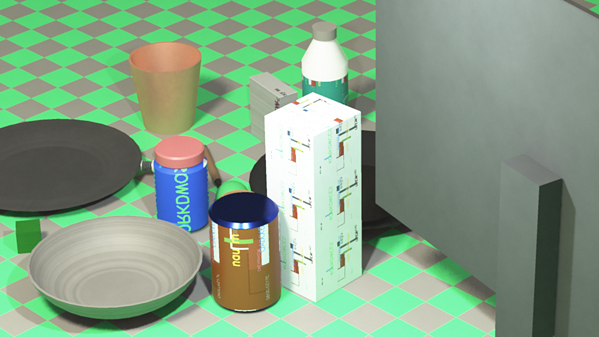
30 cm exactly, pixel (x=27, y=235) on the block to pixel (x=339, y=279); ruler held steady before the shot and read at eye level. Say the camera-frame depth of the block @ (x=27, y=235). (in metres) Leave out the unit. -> 1.76
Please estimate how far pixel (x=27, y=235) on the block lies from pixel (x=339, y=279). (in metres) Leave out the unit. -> 0.3
